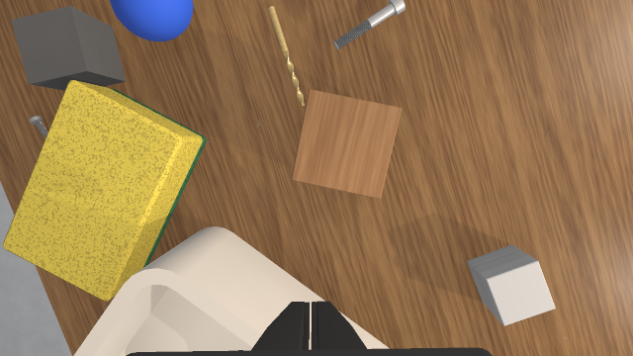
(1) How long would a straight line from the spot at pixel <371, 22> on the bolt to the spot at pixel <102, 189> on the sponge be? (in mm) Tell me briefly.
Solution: About 178mm, straight-line.
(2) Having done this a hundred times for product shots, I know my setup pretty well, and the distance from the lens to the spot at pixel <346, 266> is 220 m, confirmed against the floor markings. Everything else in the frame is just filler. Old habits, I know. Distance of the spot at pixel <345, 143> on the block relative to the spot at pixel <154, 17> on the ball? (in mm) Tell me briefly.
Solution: Estimated: 119mm.
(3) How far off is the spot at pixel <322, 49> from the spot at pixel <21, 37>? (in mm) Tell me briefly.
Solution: They're about 165mm apart.
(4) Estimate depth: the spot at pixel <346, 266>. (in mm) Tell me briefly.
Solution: About 225mm, going by the photo. Is 220 m a typo?
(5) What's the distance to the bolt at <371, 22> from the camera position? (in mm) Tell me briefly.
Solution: It's 200mm away.
